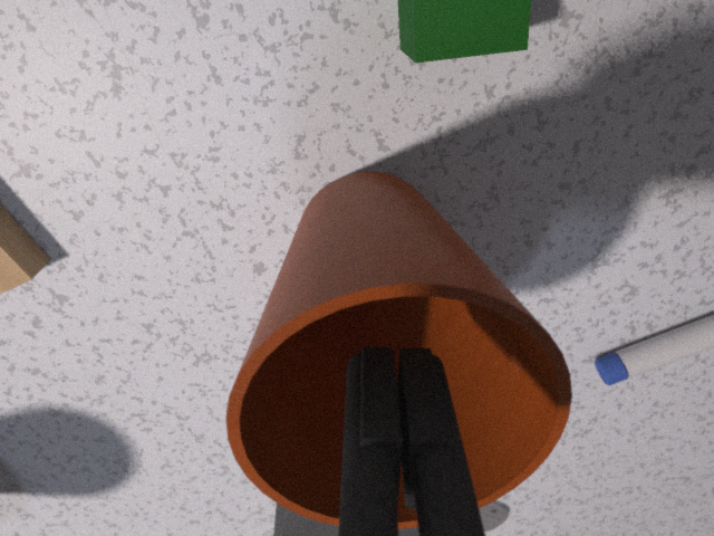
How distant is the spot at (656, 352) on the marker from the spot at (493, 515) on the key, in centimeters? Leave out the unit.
14.6
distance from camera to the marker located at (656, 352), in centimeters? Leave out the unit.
22.8
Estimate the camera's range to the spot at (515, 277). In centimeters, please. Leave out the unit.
21.6
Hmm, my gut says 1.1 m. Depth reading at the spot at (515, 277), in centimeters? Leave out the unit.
21.6
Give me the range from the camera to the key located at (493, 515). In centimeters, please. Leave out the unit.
30.1
